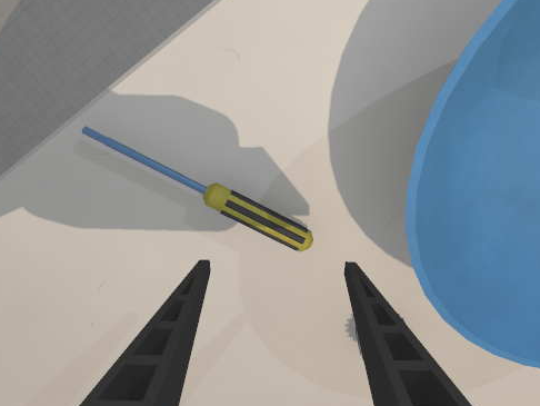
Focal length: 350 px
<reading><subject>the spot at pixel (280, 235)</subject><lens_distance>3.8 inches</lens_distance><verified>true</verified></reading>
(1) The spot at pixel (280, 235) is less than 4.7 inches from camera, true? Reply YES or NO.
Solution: YES
